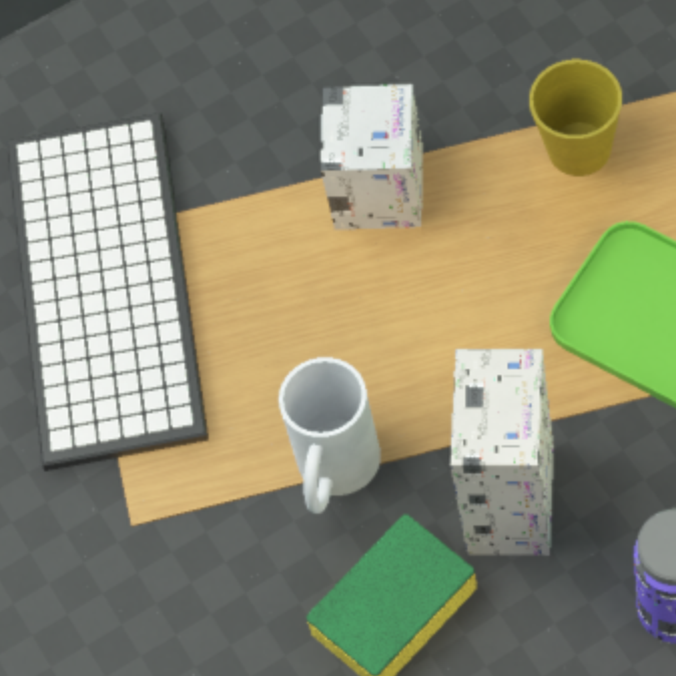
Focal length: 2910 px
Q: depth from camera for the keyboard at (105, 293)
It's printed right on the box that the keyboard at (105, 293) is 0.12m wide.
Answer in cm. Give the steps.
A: True size ≈ 12.0 cm (given)
Edge pixels: (25, 302), (186, 280)
Apparent size = √((186 − 25)² + (302 − 280)²) = 162 px
Distance = focal length × true size / apparent size = 2910 × 12.0 / 162 = 215.6 cm
